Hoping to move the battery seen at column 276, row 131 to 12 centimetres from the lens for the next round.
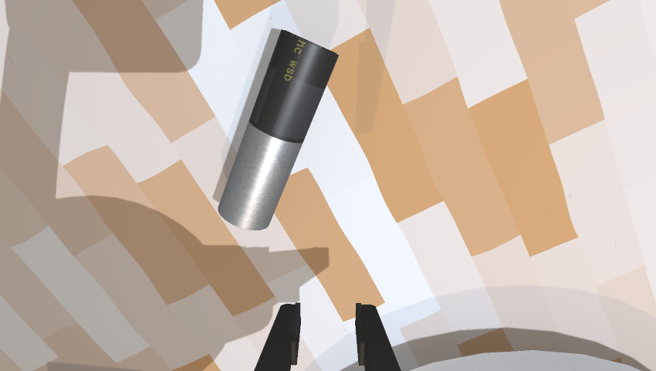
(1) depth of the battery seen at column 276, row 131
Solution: around 13 centimetres
